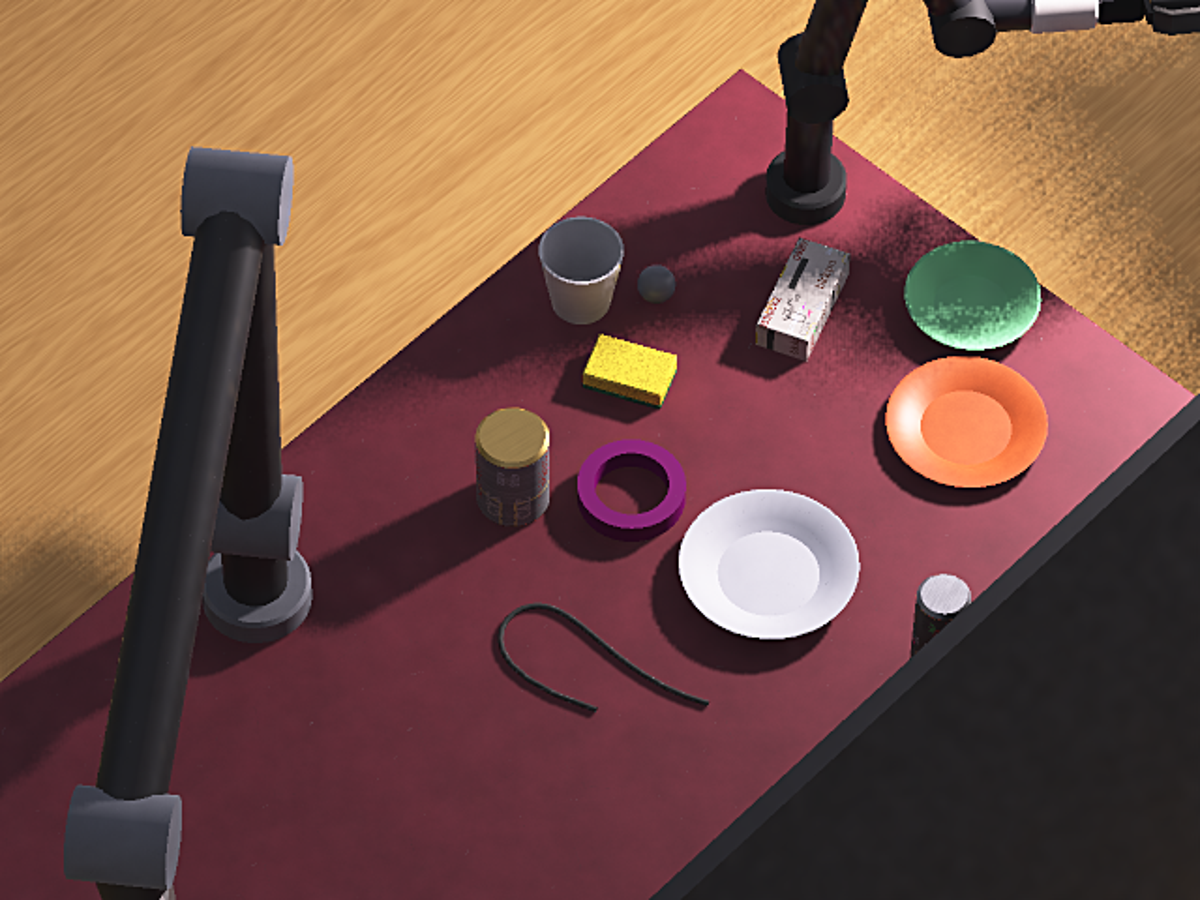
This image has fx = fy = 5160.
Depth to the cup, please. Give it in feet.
Roughly 17.6 ft.
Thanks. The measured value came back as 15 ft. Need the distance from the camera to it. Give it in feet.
15 ft.
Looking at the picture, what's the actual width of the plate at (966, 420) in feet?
Roughly 0.5 ft.
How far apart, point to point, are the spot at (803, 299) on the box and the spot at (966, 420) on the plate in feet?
Roughly 0.6 ft.
